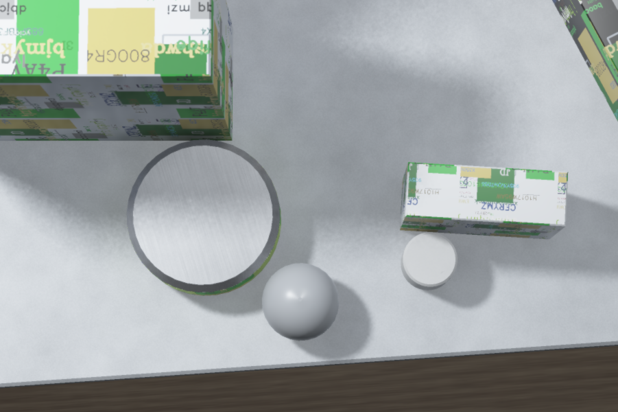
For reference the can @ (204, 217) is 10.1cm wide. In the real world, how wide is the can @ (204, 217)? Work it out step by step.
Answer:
Actual span ≈ 10.1 cm (from the question)
There's nothing to calculate: the width is 10.1 cm.
